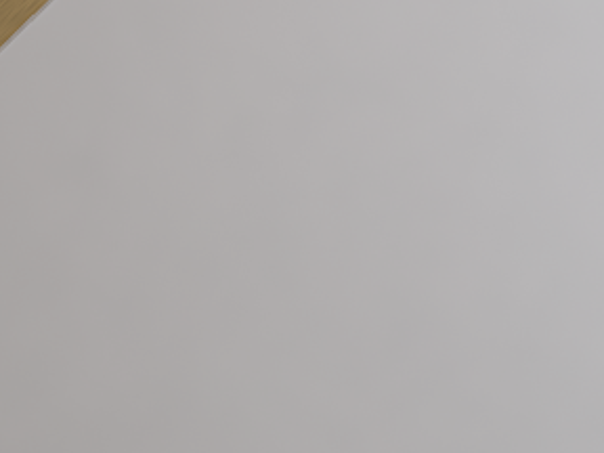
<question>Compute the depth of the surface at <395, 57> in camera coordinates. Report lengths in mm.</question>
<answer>276</answer>
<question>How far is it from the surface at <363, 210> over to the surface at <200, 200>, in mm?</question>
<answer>46</answer>
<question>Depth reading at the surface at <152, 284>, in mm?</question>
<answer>270</answer>
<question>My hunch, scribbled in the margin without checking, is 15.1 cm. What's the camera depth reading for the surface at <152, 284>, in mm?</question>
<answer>270</answer>
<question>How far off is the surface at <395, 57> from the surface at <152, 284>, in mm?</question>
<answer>93</answer>
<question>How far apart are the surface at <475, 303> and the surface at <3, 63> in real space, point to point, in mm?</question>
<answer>147</answer>
